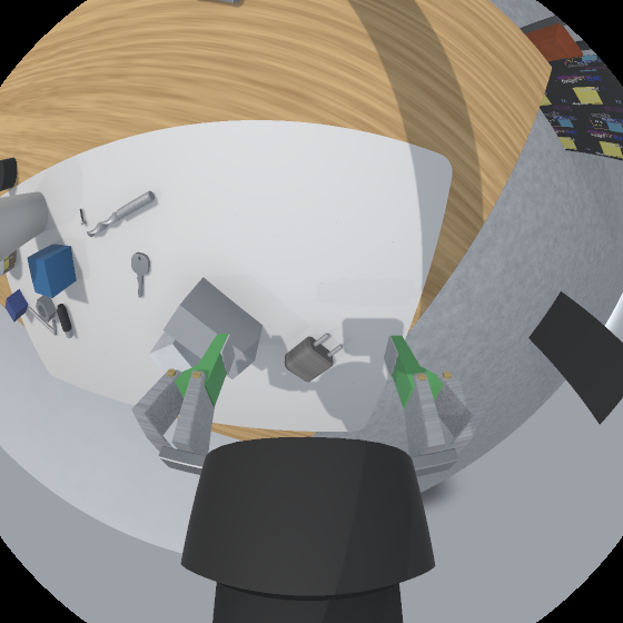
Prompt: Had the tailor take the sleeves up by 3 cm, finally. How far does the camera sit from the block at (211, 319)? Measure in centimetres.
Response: 16.7 cm

